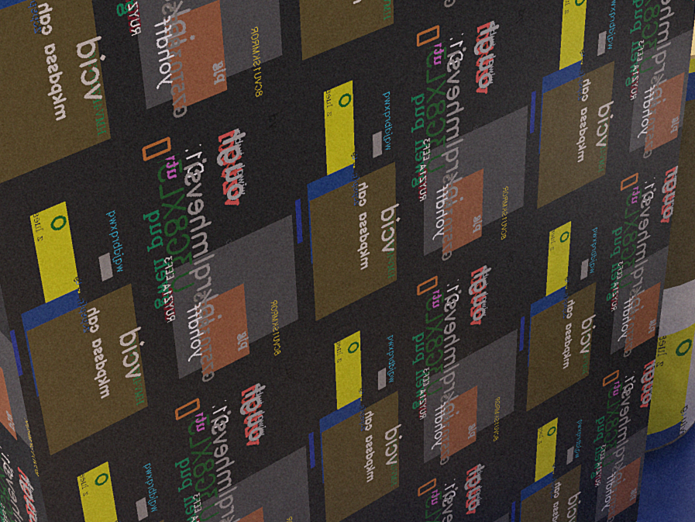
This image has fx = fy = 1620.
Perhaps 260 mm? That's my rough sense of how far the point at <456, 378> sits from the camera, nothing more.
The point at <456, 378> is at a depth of 340 mm.
